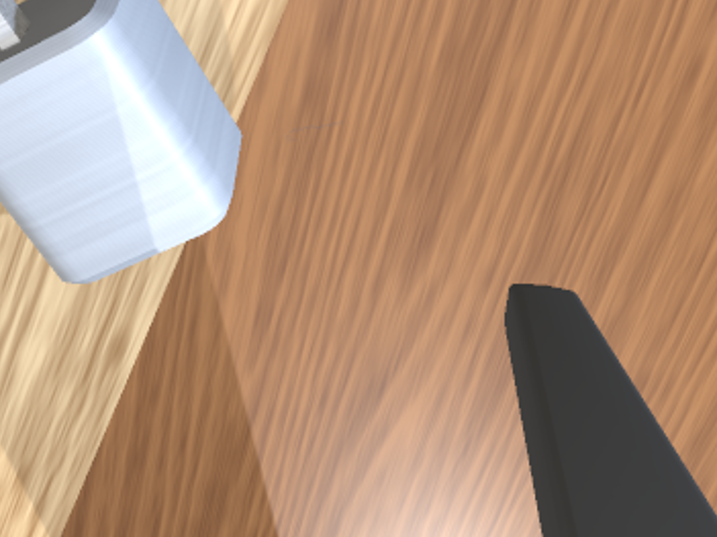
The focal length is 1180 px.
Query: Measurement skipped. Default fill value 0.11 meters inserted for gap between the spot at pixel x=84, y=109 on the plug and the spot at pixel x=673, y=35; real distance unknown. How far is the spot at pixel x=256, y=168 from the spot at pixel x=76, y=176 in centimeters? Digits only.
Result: 5.5
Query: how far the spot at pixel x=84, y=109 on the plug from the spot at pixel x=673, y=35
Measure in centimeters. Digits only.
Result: 12.1
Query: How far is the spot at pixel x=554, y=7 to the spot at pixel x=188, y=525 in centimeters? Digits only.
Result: 17.4
